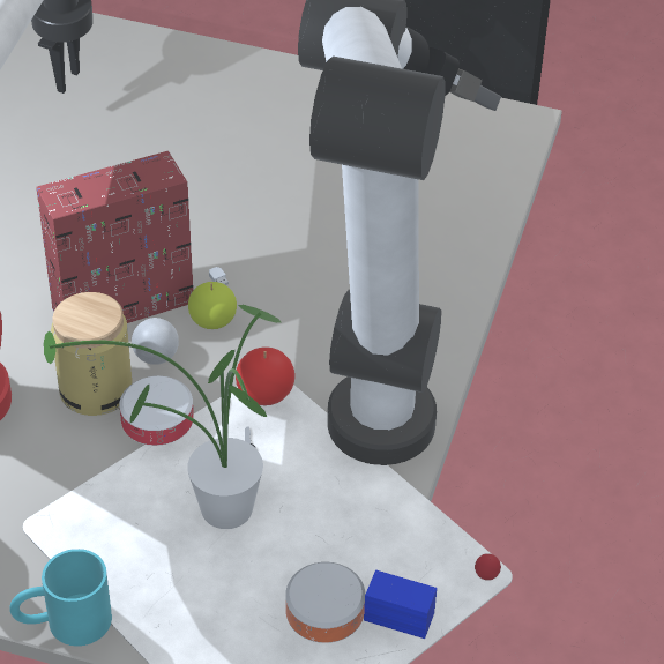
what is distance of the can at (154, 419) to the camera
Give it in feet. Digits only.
6.6
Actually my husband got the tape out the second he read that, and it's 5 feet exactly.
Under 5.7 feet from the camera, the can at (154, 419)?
Yes
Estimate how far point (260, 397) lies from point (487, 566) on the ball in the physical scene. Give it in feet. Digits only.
0.9
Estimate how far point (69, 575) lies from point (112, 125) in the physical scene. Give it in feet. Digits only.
2
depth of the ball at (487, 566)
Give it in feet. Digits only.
4.7
